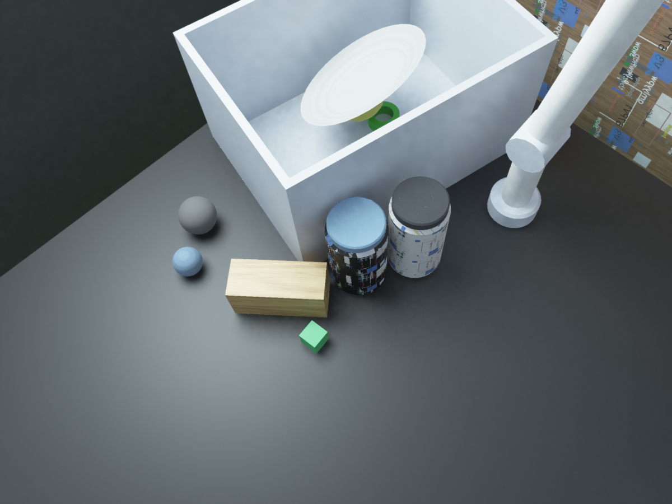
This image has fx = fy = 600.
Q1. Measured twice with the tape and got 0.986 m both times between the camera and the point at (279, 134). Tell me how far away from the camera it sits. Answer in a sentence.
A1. The distance from the camera to the point at (279, 134) is 0.986 m.

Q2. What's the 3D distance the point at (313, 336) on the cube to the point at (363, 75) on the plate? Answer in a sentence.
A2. A straight line from the point at (313, 336) on the cube to the point at (363, 75) on the plate would be 0.383 m long.

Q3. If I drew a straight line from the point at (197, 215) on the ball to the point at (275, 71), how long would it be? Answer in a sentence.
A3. Going straight from the point at (197, 215) on the ball to the point at (275, 71) covers 0.266 m.

